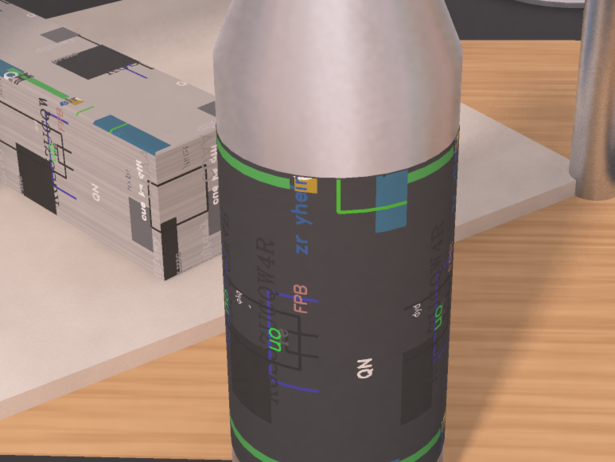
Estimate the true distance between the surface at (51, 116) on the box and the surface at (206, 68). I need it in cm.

They're about 13.5 cm apart.

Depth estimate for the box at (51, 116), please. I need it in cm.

Its depth is about 43.5 cm.

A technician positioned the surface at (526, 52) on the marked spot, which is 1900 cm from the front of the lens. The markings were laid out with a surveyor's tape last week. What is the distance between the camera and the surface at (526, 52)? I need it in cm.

Roughly 58.5 cm. The 1900 cm figure must have the wrong number or unit.

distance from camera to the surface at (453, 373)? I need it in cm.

The camera is 39 cm from the surface at (453, 373).

